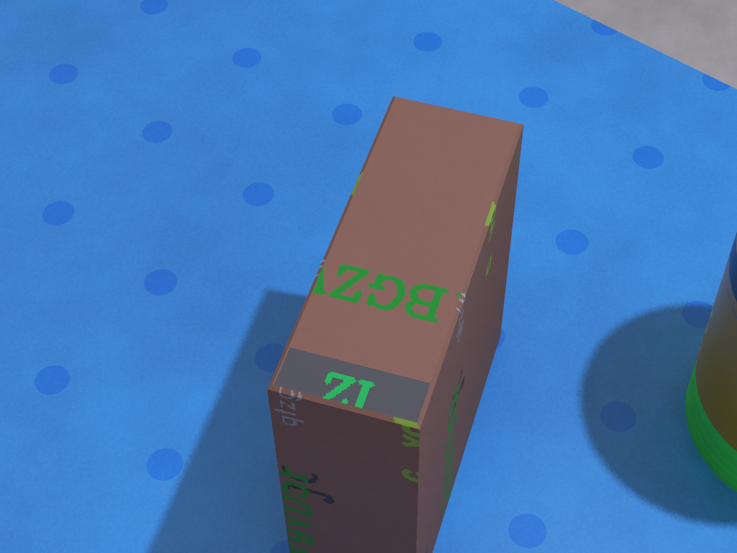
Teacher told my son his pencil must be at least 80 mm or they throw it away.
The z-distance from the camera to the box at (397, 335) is 255 mm.
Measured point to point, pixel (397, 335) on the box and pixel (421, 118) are 58 mm apart.
